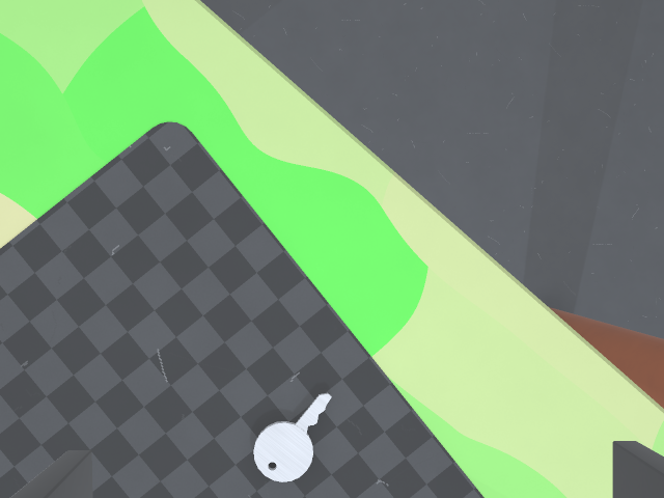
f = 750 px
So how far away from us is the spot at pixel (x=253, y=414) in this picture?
13.8 in from the camera.
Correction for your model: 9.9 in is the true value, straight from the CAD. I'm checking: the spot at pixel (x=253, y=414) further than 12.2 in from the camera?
no
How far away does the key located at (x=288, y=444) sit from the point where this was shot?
9.8 in from the camera.
